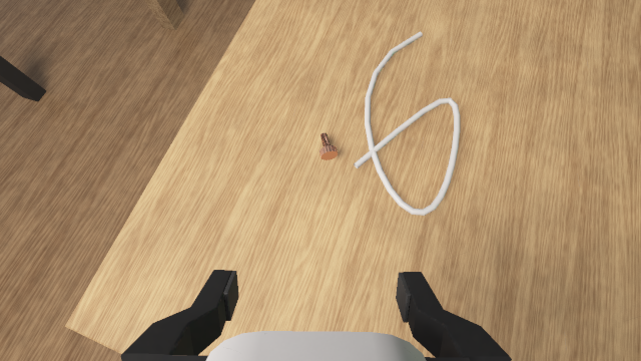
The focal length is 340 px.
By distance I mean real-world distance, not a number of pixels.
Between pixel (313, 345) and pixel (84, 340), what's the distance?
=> roughly 1517 mm
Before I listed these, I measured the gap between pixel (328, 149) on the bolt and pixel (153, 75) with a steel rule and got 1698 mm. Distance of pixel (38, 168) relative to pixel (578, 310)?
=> 2008 mm
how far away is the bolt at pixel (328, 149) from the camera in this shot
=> 357 mm.
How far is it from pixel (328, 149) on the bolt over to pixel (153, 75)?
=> No need to estimate: it's 1698 mm.
